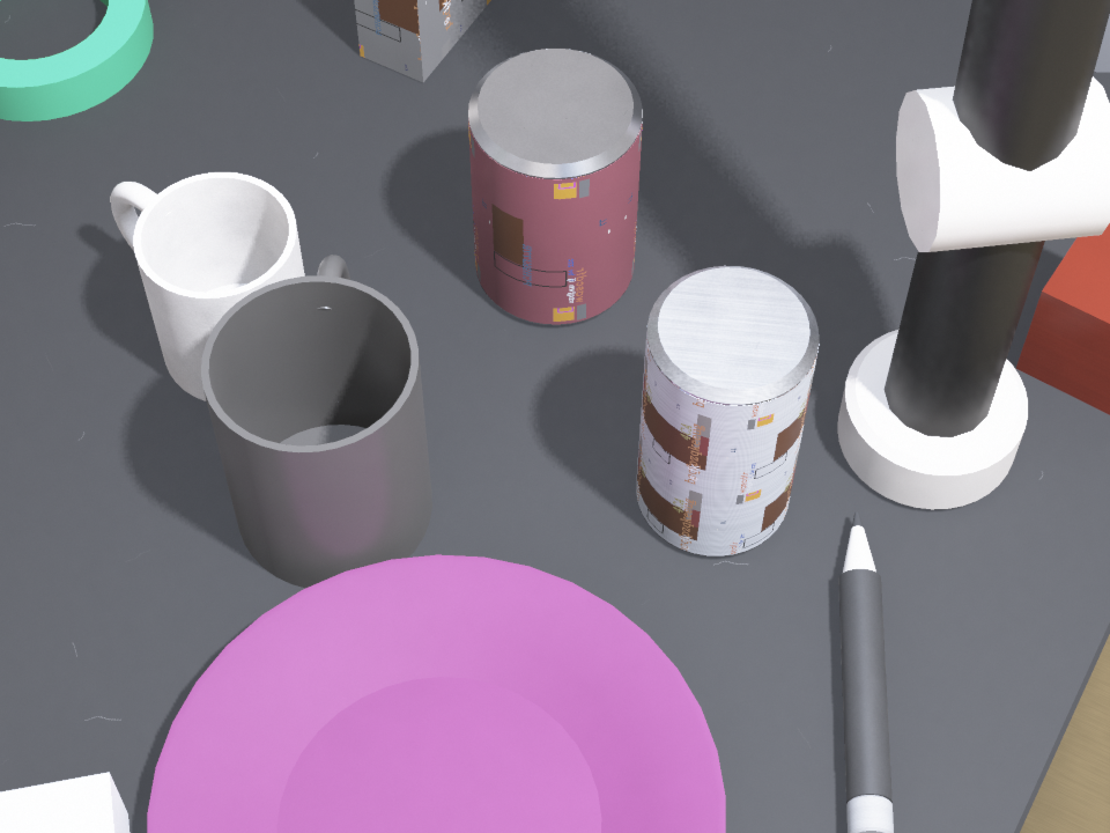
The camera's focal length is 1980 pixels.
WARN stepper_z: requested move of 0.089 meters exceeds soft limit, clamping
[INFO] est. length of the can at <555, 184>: 0.13 meters.
